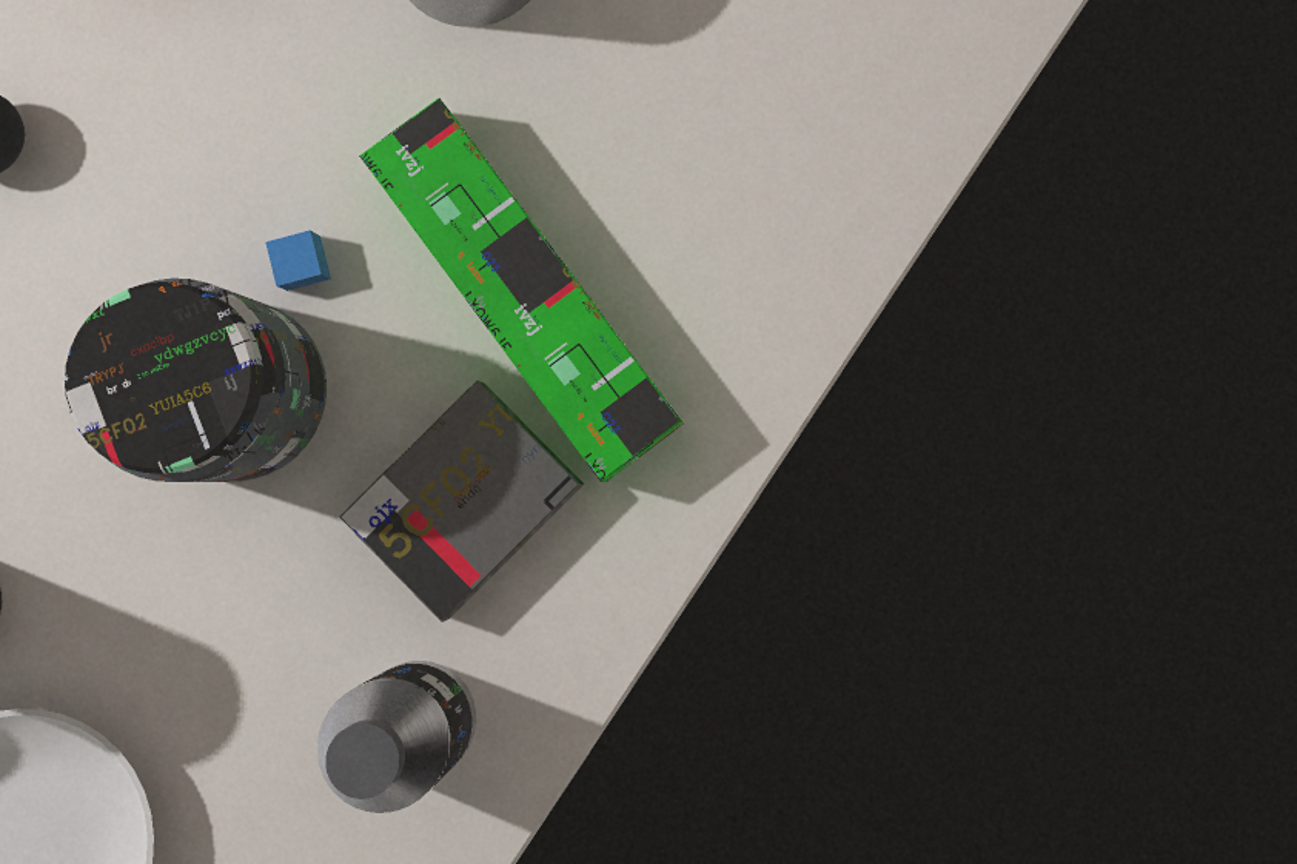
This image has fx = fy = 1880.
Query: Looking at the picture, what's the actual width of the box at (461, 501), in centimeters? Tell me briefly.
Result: Just about 9.1 centimetres.
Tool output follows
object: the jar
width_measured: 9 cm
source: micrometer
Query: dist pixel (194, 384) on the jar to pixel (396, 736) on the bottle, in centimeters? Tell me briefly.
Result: It comes to 17.7 centimetres.
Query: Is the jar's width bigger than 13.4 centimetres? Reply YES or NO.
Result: NO.
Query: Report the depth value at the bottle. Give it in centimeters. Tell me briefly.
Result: That's 81.1 centimetres.
